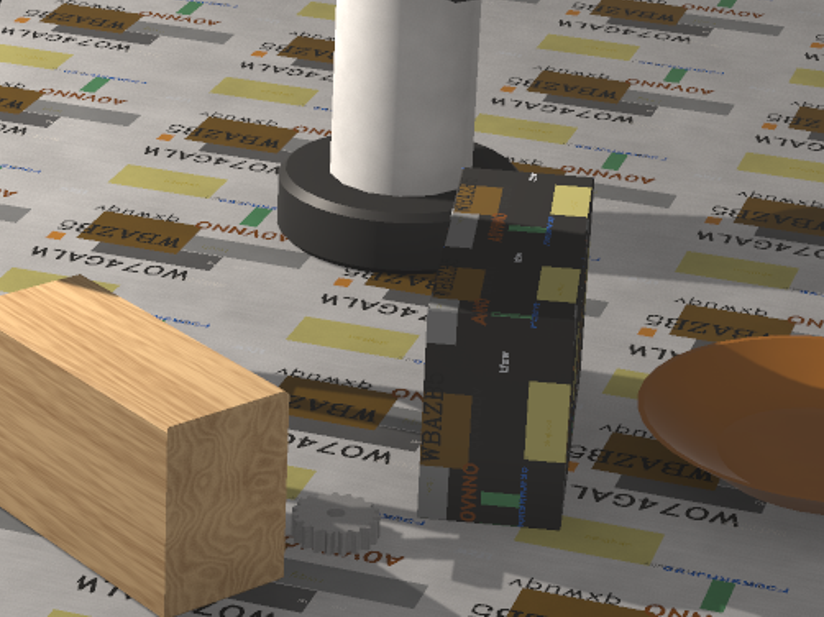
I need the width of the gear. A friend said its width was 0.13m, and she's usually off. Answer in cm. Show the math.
Depth ≈ 135.1 cm
Endpoints: (291, 524), (379, 524)
Apparent size = 379 − 291 = 88 px
Focal length ≈ 3090 px
Physical size = depth × apparent size / focal length = 135.1 × 88 / 3090 = 3.8 cm
